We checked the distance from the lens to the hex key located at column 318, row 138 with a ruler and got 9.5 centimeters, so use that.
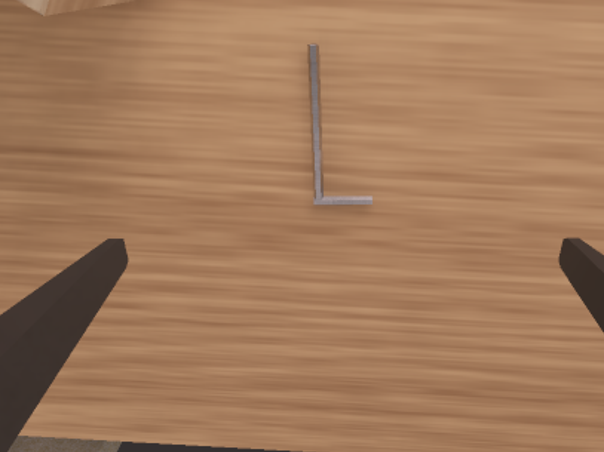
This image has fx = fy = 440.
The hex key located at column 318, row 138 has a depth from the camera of 9.5 centimeters.
